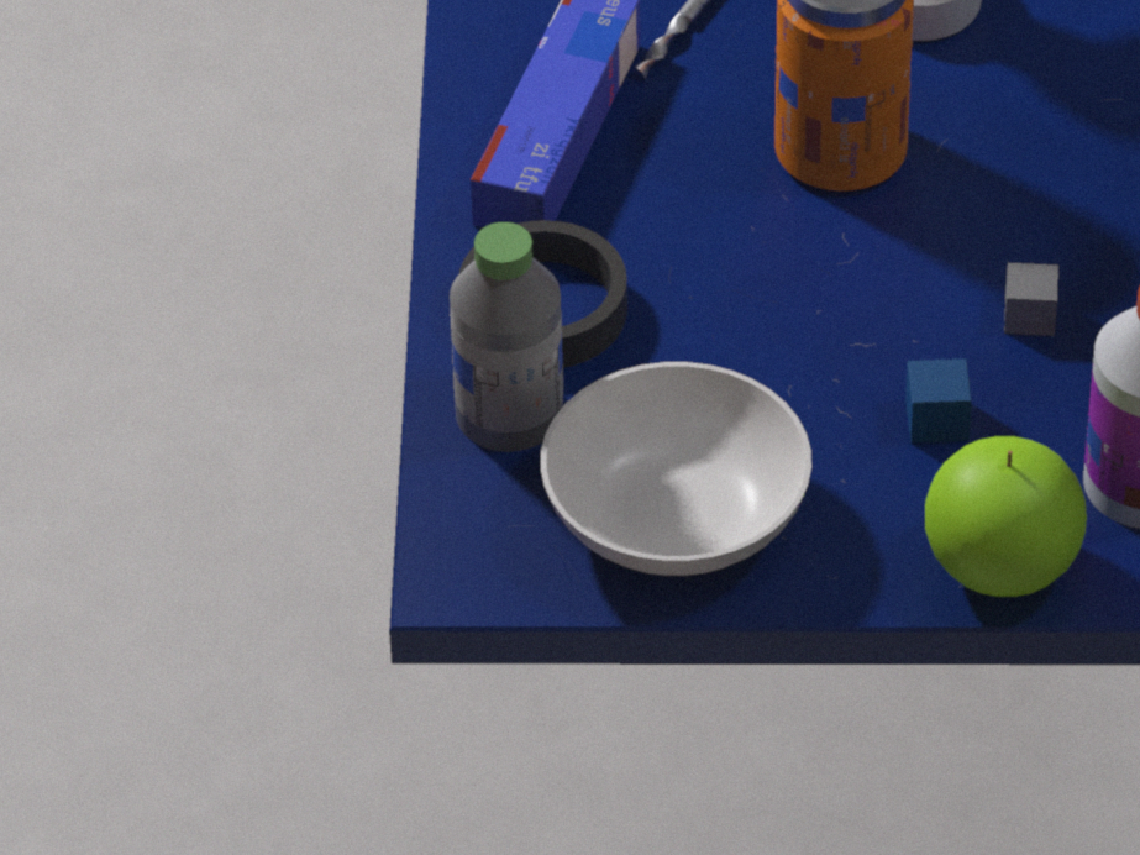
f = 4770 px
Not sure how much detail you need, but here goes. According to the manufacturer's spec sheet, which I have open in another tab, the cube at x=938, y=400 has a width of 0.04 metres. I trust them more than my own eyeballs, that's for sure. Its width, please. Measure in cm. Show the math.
Physical size = 4.0 cm, as given
There's nothing to calculate: the width is 4.0 cm.
